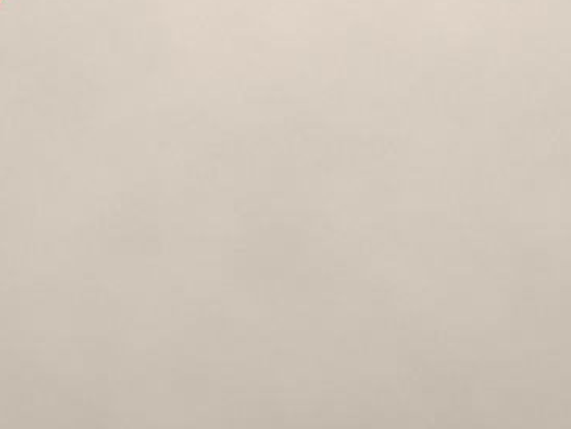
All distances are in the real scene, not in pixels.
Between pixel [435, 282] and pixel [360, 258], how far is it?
0.7 inches
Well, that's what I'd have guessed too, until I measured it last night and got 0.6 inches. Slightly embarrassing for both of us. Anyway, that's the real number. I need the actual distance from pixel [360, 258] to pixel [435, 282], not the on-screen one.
0.6 inches
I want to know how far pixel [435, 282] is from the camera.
6.2 inches
